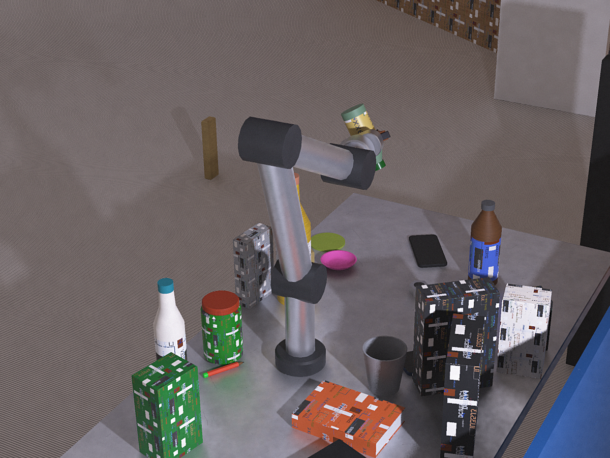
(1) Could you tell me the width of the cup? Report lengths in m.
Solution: 0.08 meters
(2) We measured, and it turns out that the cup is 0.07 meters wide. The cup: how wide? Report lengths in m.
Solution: 0.07 meters
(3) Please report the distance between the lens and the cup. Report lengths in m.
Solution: 1.99 meters
